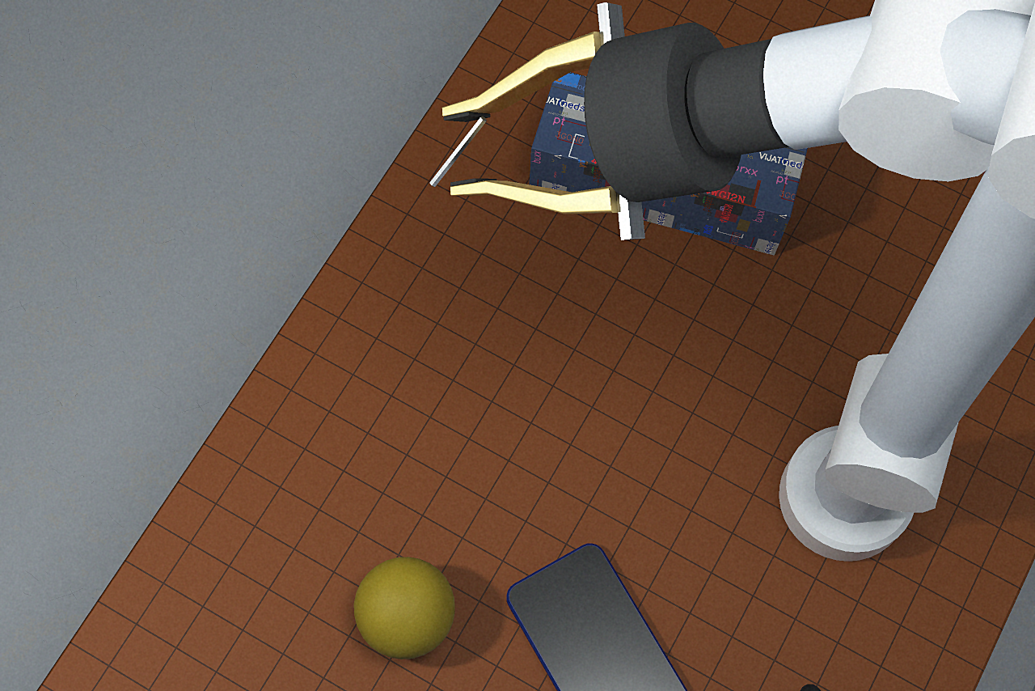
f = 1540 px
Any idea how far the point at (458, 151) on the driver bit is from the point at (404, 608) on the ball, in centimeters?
About 32.6 centimetres, straight-line.
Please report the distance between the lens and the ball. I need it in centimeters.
The camera is 98.6 centimetres from the ball.
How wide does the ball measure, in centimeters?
About 6.5 centimetres.
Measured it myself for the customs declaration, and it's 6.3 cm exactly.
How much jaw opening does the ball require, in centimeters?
6.3 centimetres
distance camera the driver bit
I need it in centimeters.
The depth is 78.2 centimetres.
